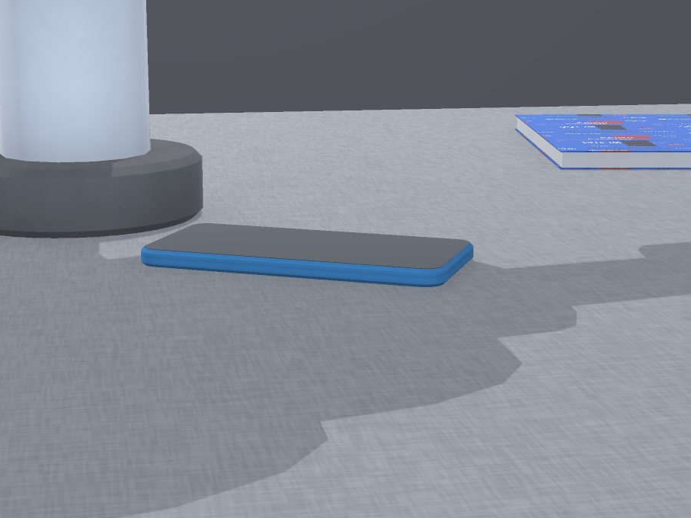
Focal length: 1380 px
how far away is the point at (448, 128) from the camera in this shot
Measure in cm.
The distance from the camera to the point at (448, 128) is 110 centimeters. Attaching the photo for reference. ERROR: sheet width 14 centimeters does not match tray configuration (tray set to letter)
110
